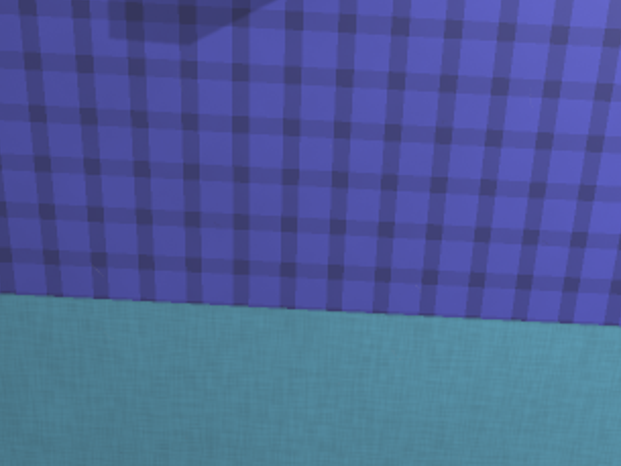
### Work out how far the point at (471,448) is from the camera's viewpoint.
approx. 0.375 m

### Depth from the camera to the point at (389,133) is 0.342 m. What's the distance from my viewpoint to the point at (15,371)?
approx. 0.4 m

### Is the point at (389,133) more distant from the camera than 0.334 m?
yes

